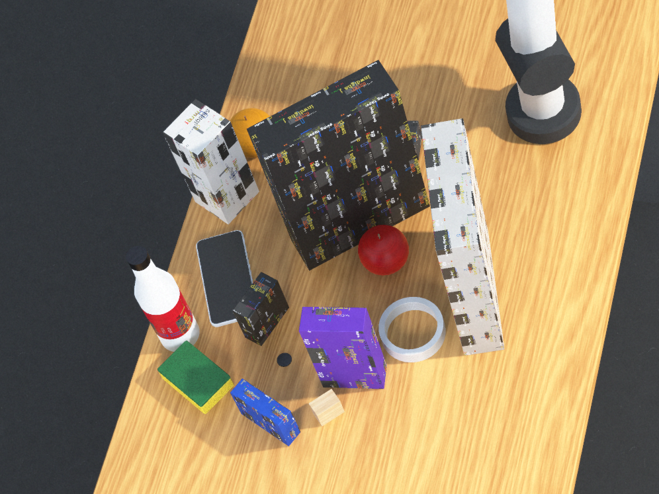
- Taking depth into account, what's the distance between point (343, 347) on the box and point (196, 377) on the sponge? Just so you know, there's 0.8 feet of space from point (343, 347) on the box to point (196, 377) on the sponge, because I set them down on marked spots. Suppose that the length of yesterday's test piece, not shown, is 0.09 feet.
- 0.8 feet
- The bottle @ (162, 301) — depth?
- 8.1 feet
